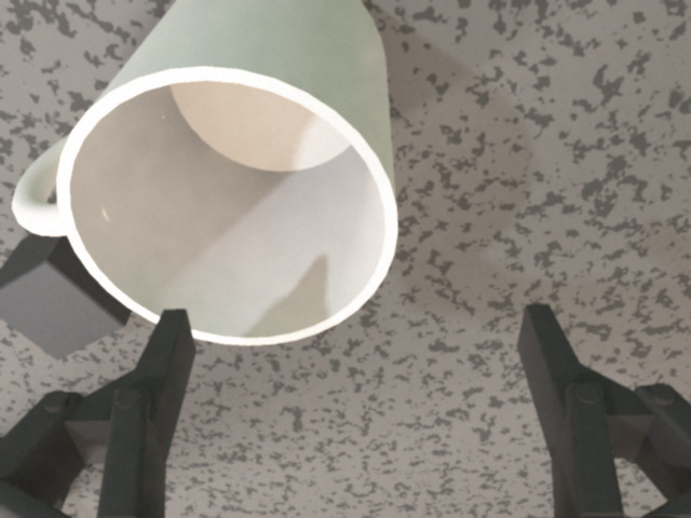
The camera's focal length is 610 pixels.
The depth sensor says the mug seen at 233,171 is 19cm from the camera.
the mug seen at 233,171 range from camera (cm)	19
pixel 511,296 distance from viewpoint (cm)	23.2
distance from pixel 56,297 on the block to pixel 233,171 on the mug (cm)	6.9
